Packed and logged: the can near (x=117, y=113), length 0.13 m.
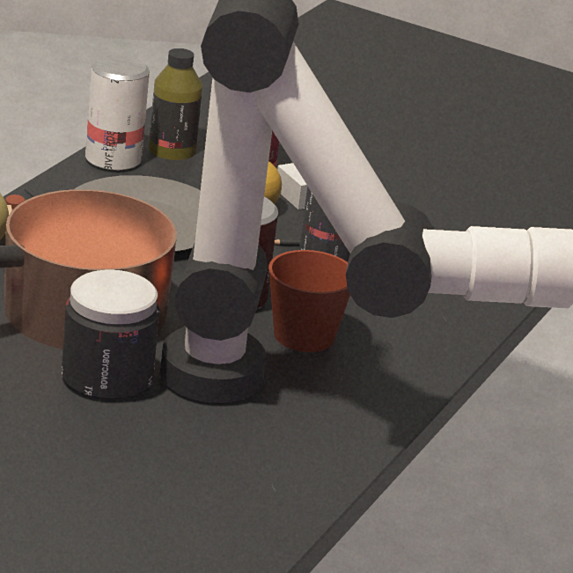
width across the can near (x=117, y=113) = 0.06 m
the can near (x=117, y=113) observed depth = 2.28 m
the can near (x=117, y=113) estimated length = 0.13 m
